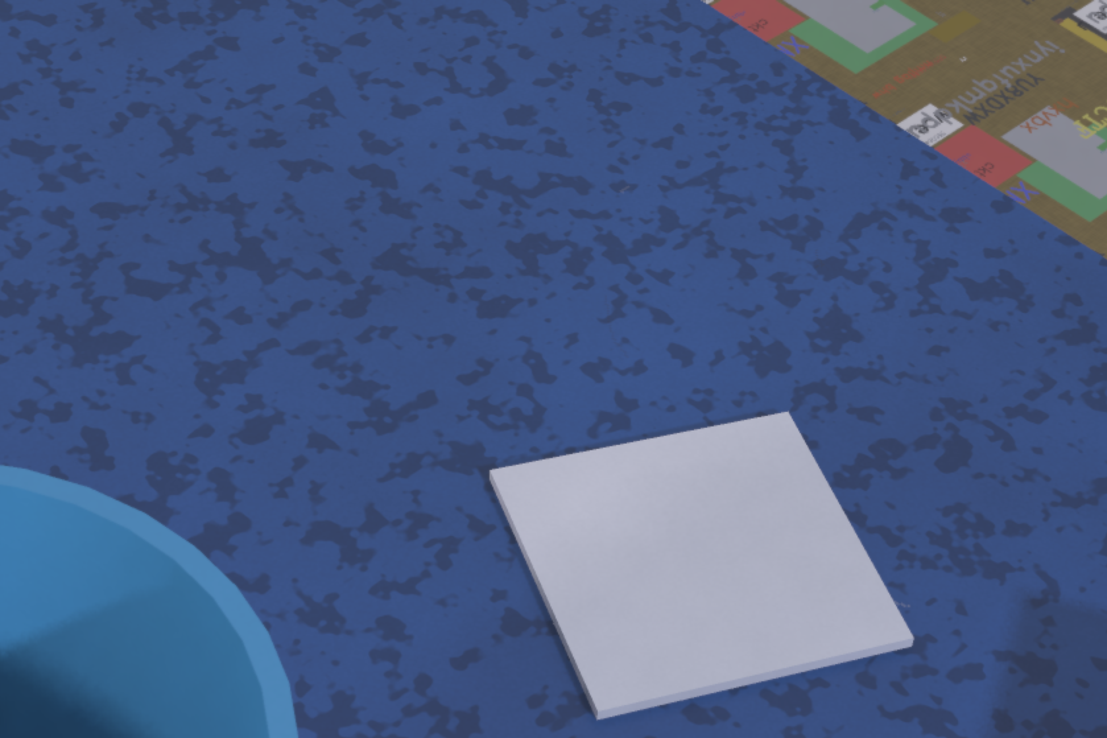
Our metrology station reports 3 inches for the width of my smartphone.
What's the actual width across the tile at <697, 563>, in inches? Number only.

2.2

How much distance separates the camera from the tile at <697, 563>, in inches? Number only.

17.4

